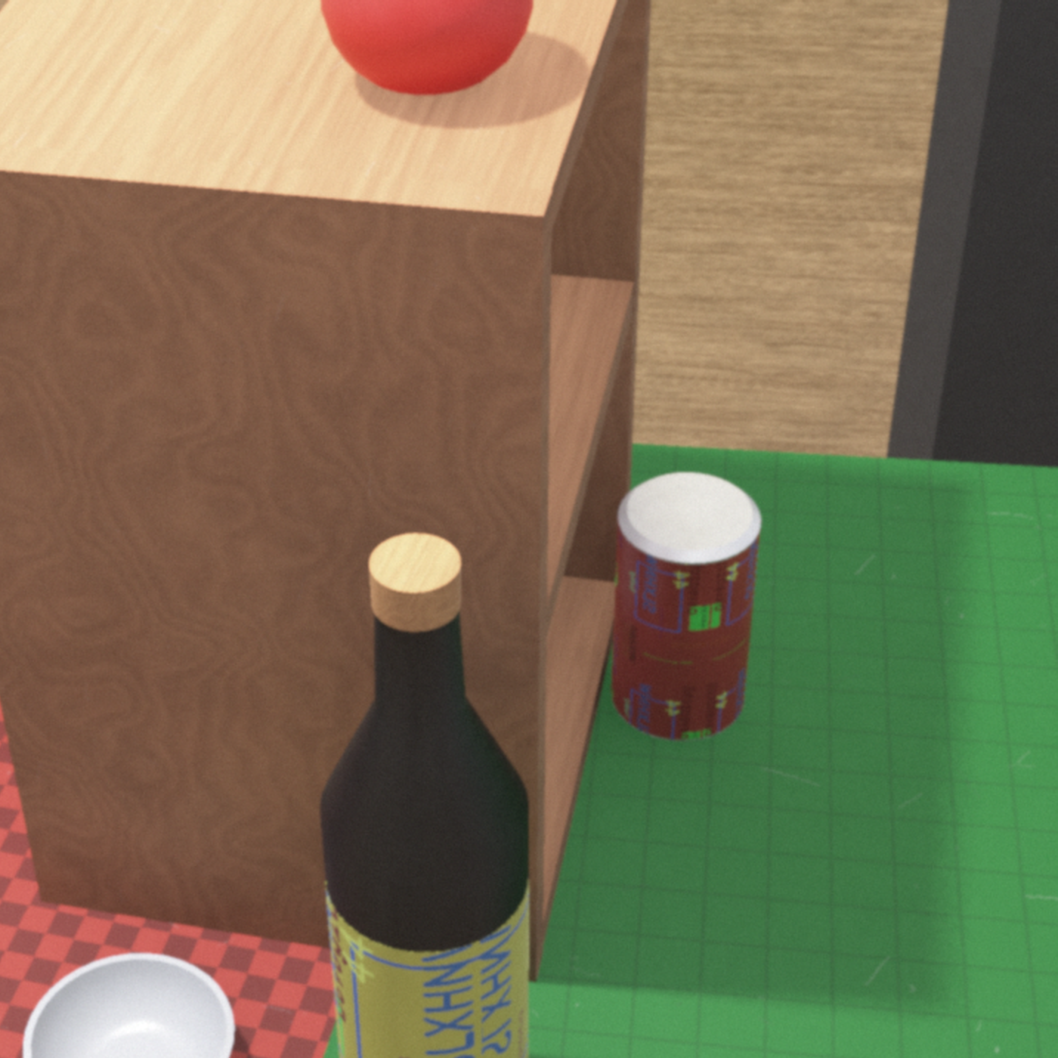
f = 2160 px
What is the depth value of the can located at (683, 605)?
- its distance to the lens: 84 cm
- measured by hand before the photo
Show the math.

Distance ≈ 84.0 cm, as given
So the depth is 84.0 cm.
